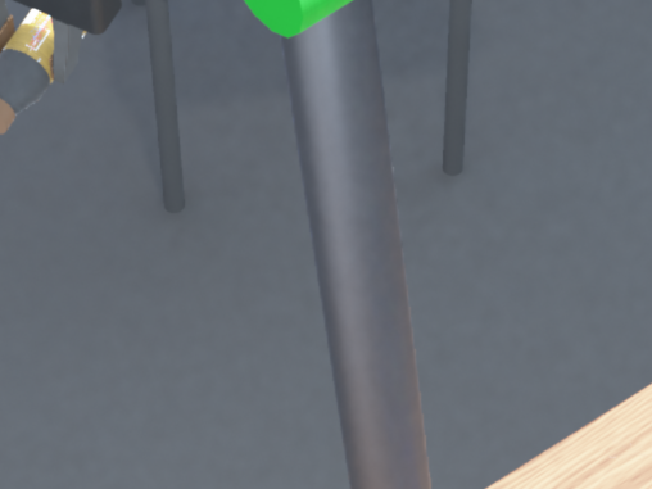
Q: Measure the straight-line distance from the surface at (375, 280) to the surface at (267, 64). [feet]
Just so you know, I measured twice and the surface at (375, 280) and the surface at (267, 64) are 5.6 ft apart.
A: The segment joining the surface at (375, 280) and the surface at (267, 64) has a length of 5.6 ft.
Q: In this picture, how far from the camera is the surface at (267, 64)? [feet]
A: The range from the camera to the surface at (267, 64) is 10.1 ft.
